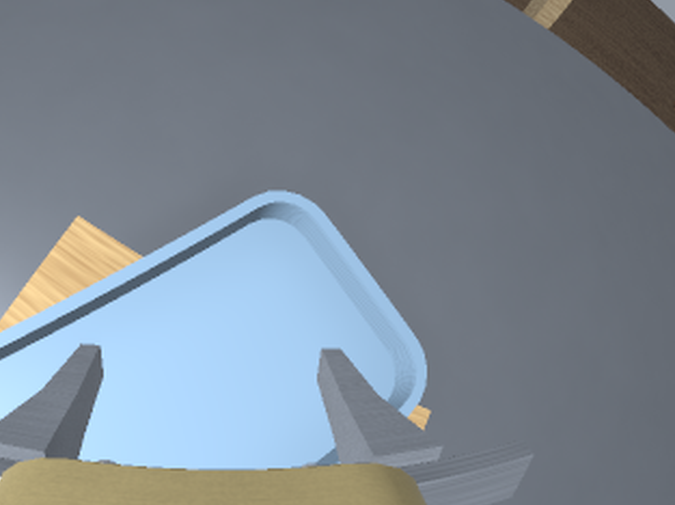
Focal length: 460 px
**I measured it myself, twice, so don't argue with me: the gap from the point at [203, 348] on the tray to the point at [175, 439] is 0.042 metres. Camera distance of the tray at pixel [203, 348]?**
Depth: 0.193 metres.

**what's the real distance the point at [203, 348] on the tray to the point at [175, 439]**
It's 0.042 metres.

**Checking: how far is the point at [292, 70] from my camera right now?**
The depth is 0.268 metres.

